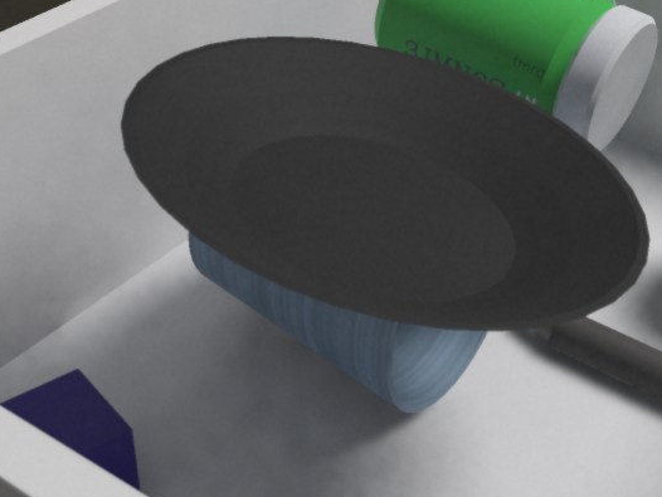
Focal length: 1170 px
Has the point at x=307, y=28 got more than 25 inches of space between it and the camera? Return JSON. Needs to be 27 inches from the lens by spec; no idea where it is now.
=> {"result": false}
